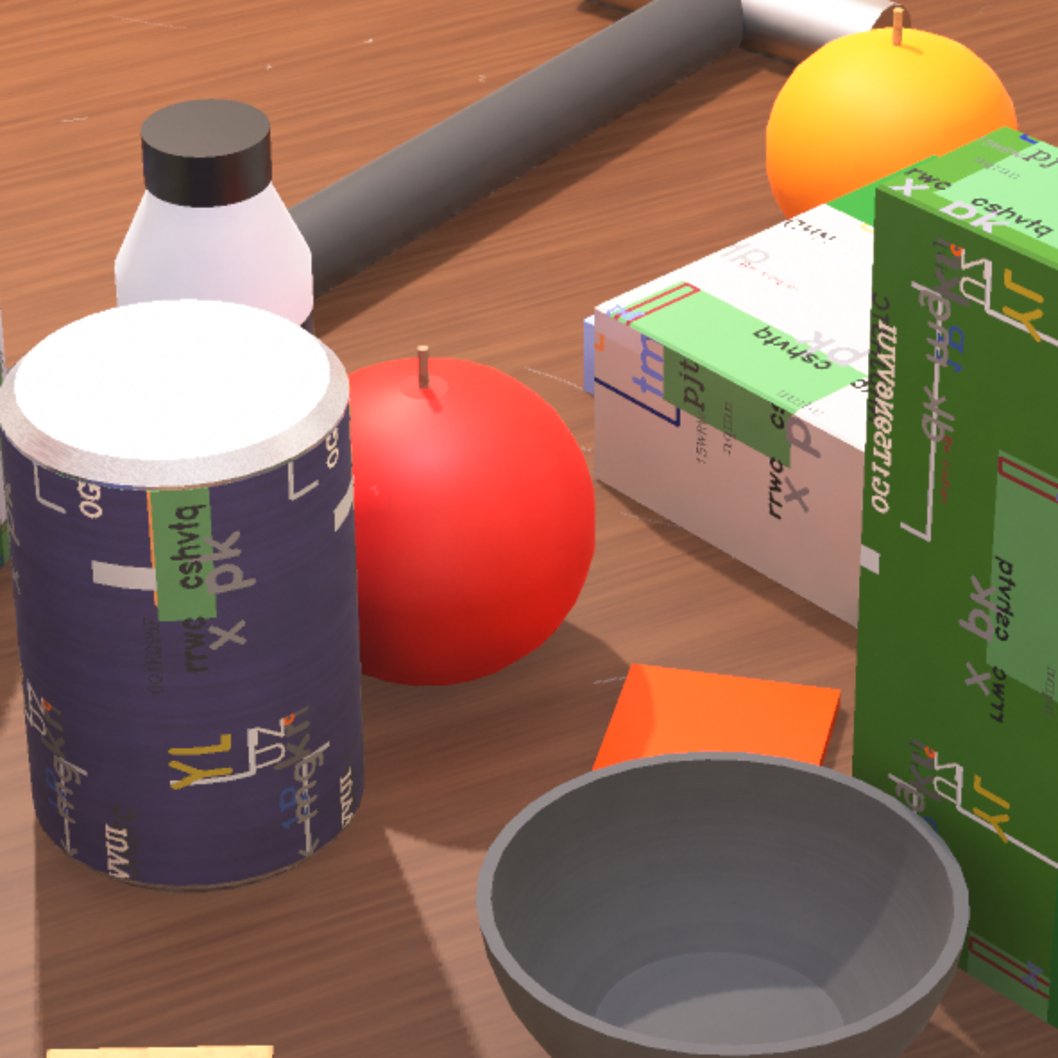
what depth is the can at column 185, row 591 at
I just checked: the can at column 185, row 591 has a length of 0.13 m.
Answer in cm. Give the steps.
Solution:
True size ≈ 13.0 cm, as given
Opposite edges: (169, 301), (192, 889)
Size in the image = √((192 - 169)² + (889 - 301)²) = 588 px
Focal length ≈ 3930 px
Distance = focal length × true size / size in the image = 3930 × 13.0 / 588 = 86.9 cm
